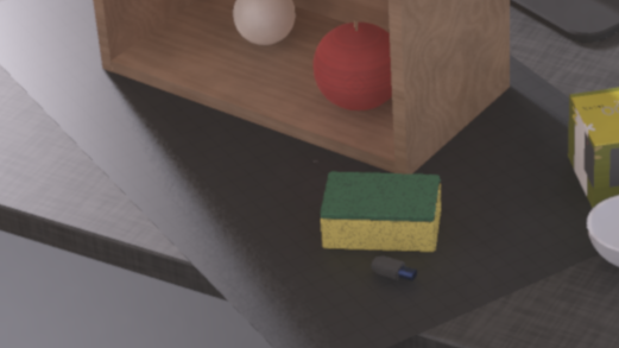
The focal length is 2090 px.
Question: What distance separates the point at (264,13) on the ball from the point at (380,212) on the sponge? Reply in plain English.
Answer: 0.3 metres or so.

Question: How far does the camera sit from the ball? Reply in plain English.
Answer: Roughly 1.89 metres from the viewpoint.

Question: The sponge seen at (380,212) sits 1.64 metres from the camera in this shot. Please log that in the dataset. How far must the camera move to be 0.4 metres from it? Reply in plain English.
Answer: It works out to 1.24 metres.

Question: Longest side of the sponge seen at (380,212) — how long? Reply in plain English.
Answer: It's 0.09 metres long.

